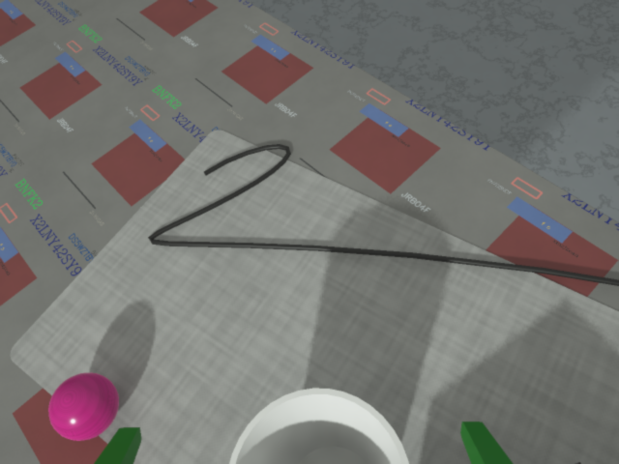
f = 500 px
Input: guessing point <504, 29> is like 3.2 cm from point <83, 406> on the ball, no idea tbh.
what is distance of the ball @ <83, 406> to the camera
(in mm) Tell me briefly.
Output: 312 millimetres.
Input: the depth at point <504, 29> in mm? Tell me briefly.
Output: About 1746 millimetres.
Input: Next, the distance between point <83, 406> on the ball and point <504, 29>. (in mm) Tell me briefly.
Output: Estimated: 1848 millimetres.
